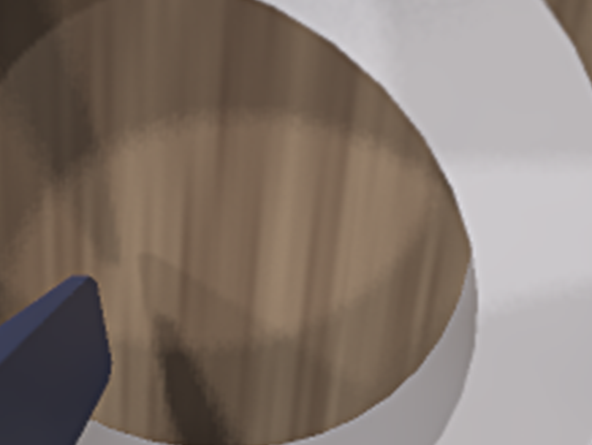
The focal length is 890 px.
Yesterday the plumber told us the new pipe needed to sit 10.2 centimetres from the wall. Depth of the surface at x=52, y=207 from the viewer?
Close to 12.9 centimetres.

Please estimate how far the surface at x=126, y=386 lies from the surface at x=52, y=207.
About 3 centimetres, straight-line.

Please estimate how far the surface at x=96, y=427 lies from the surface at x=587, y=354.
That's roughly 7.8 centimetres.

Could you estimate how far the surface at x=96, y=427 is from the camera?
14.2 centimetres from the camera.

